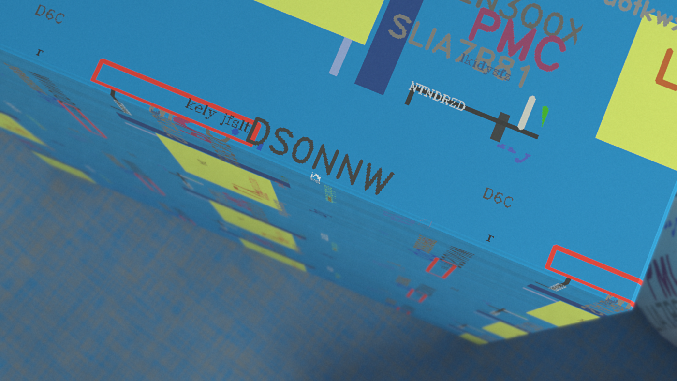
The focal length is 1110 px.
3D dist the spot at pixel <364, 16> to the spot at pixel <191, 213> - 18cm
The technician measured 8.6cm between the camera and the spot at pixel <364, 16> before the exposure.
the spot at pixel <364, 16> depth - 8.6cm
